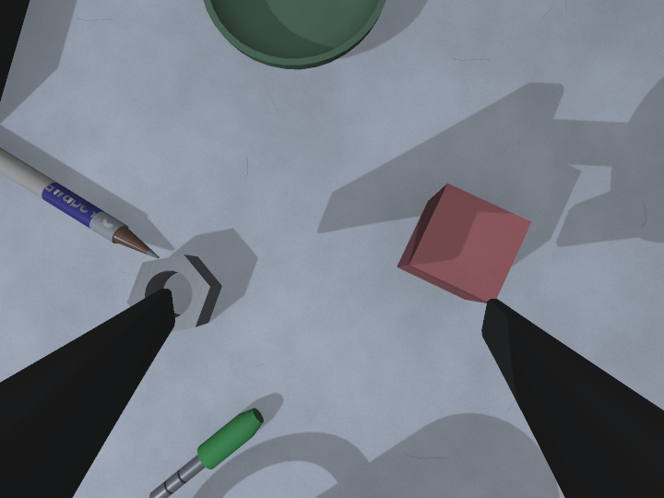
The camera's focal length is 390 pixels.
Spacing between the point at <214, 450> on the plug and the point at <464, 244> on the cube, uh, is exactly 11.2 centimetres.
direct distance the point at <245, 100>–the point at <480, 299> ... 11.7 centimetres
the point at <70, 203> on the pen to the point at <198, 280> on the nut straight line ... 6 centimetres
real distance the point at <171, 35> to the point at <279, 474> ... 18 centimetres
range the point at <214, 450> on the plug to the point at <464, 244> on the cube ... 11.2 centimetres
